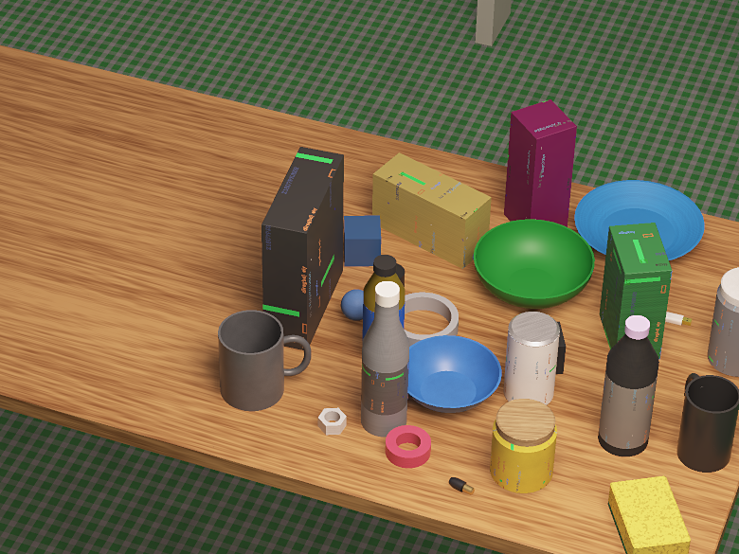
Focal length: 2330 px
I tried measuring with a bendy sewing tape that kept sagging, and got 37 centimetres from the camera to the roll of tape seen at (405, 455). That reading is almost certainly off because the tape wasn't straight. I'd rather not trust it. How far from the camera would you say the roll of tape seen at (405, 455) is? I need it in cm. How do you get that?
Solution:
Real size ≈ 5.7 cm
Opposite edges: (386, 446), (430, 446)
Size in the image = 430 - 386 = 44 px
Distance from the camera = focal length · real size / size in the image = 2330 · 5.7 / 44 = 301.8 cm
